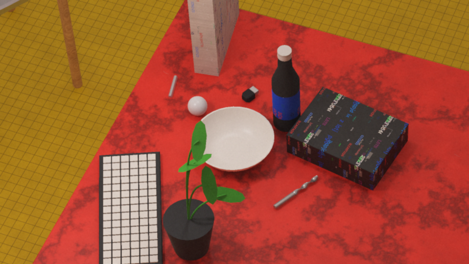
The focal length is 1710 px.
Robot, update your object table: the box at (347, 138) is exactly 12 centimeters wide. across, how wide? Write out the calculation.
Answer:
Real size ~ 12.0 cm (given)
Answer: 12.0 cm
